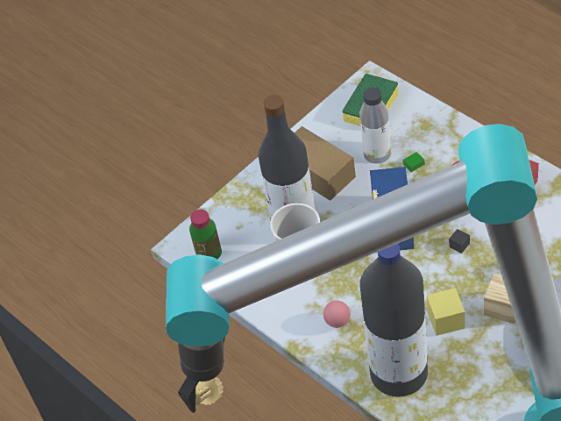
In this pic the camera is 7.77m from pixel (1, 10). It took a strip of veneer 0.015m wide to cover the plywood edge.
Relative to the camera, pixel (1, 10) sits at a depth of 7.77m.
